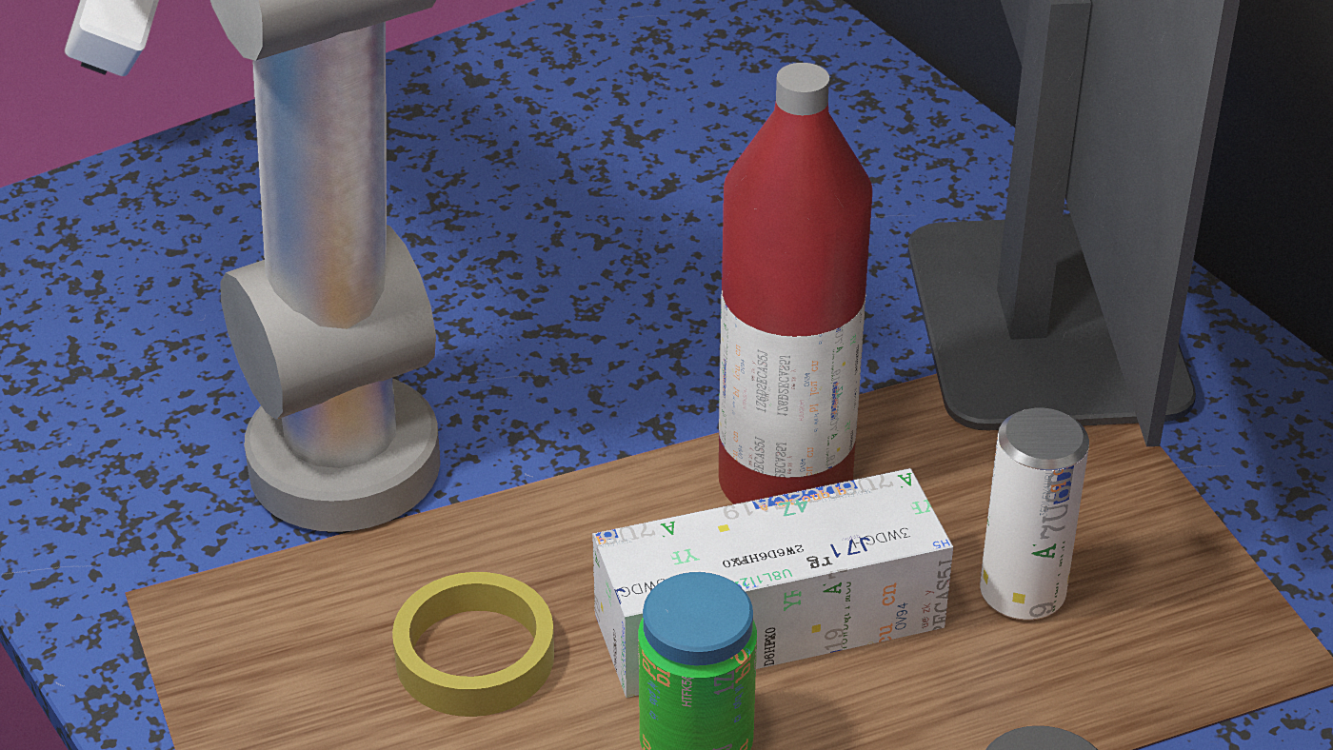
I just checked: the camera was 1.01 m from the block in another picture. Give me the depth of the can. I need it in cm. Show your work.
Actual span ≈ 5.2 cm
Opposite edges: (989, 507), (1077, 520)
Span in the image = √((1077 − 989)² + (520 − 507)²) = 89 px
Focal length ≈ 2450 px
Distance from the camera = focal length × actual span / span in the image = 2450 × 5.2 / 89 = 143.1 cm
